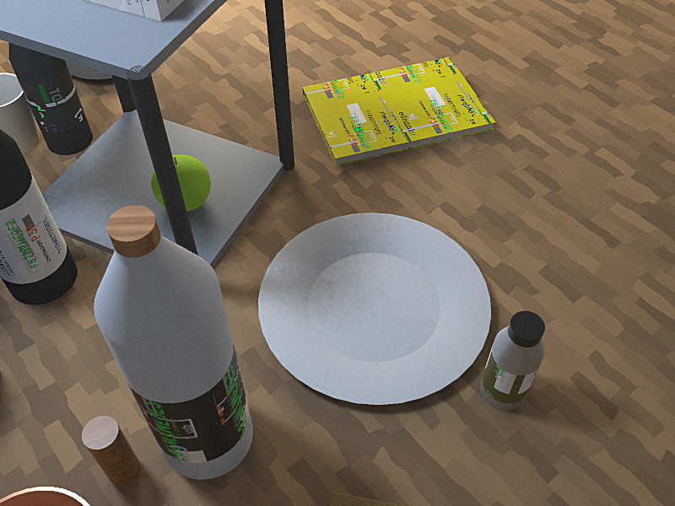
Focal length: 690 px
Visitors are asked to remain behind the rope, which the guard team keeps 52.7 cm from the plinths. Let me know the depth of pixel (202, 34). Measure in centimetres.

109

